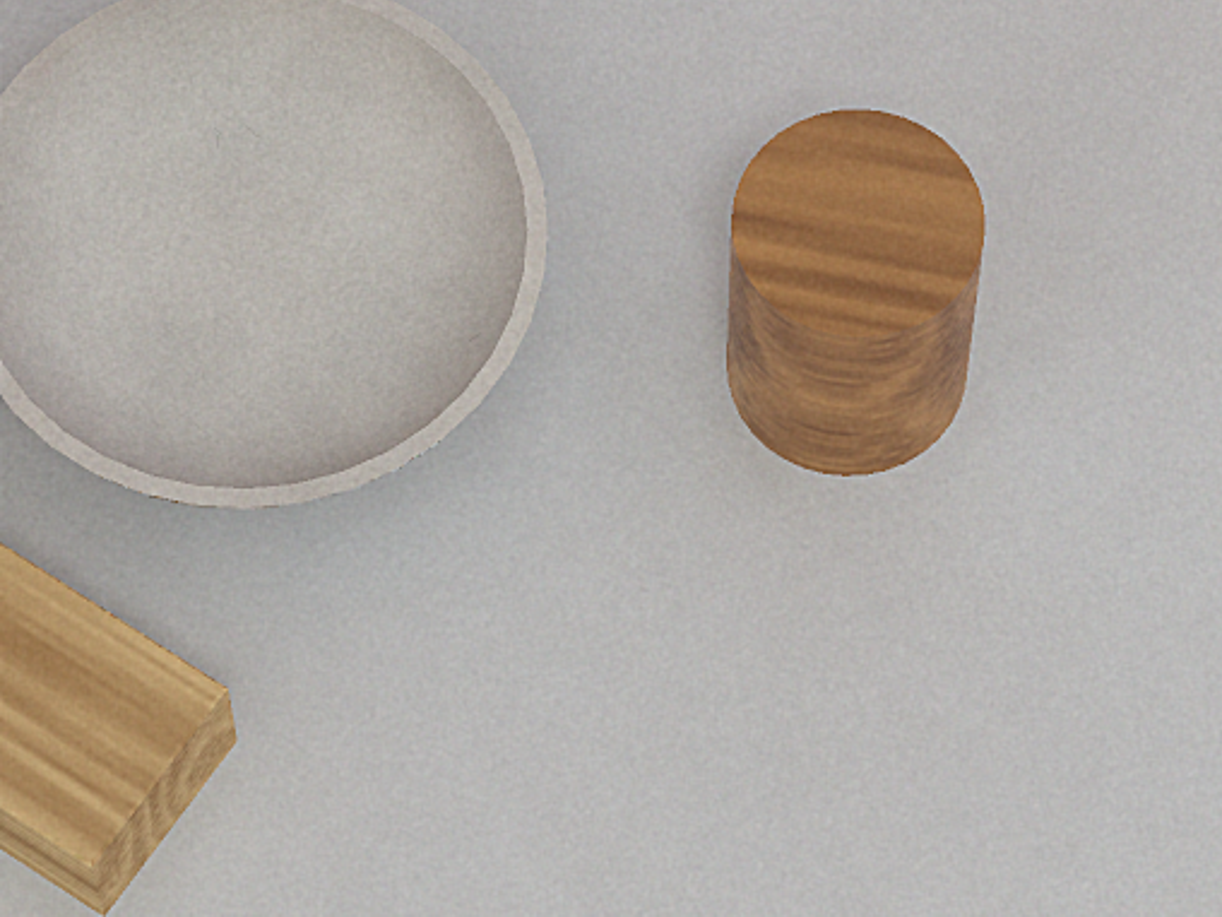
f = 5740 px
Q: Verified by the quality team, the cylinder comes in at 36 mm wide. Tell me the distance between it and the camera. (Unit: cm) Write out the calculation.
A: Actual span ≈ 3.6 cm, as given
Edges: (729, 277), (974, 307)
Span in the image = √((974 − 729)² + (307 − 277)²) = 247 px
Distance = focal length × actual span ÷ span in the image = 5740 × 3.6 ÷ 247 = 83.7 cm
